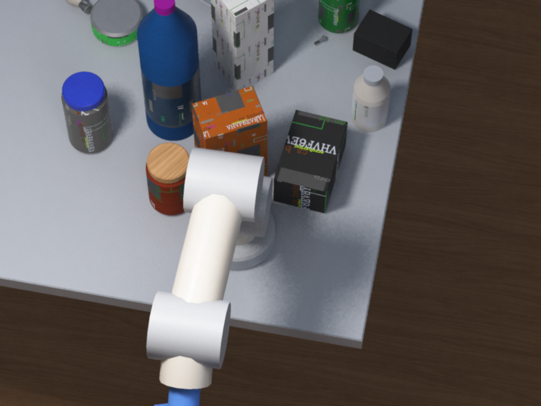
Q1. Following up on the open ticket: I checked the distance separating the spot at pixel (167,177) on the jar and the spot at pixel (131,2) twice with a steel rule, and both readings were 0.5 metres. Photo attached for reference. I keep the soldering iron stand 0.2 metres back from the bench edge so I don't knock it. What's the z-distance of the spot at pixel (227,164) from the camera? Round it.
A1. It's 3 metres away.

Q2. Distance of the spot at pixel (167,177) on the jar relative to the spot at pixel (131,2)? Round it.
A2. It comes to 0.5 metres.

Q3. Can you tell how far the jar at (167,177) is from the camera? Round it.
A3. 3.3 metres from the camera.

